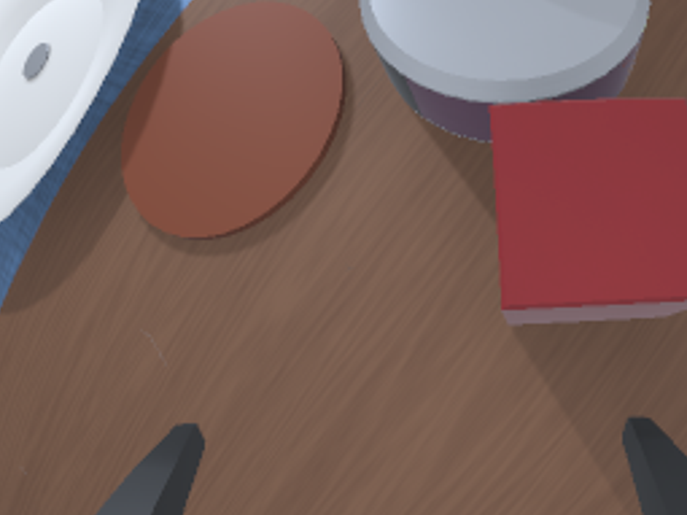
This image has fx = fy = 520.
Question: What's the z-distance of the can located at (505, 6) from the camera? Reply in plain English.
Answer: Looks like 12.3cm.

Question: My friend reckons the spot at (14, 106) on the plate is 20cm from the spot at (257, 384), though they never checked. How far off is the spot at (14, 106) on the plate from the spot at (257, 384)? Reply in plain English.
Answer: Straight line: 21.7cm.

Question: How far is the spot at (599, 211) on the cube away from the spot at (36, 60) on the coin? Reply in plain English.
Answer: Estimated: 28.7cm.

